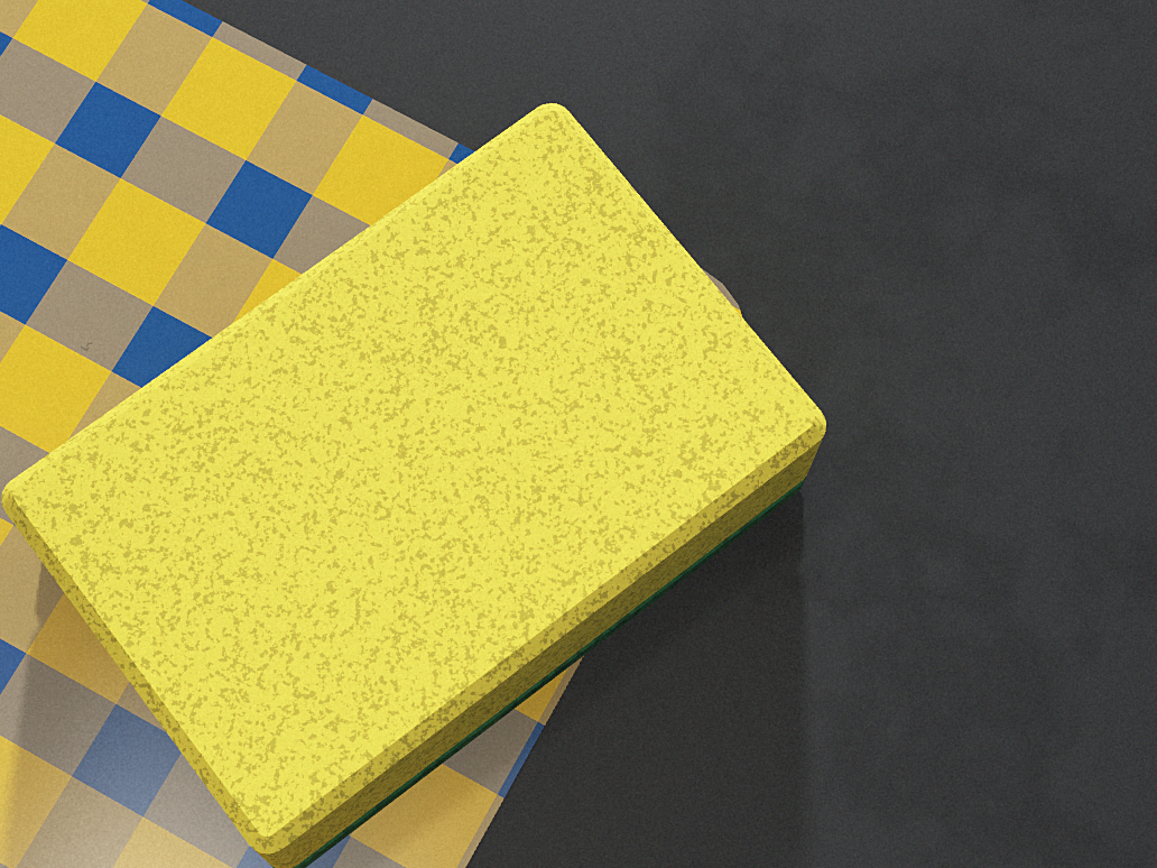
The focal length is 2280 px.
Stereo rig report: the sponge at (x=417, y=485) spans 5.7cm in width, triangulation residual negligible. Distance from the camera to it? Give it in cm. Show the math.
Physical size = 5.7 cm, as given
Edges: (285, 286), (564, 668)
Size in the image = sqrt((564 - 285)**2 + (668 - 286)**2) = 473 px
Depth = focal length * physical size / size in the image = 2280 * 5.7 / 473 = 27.5 cm
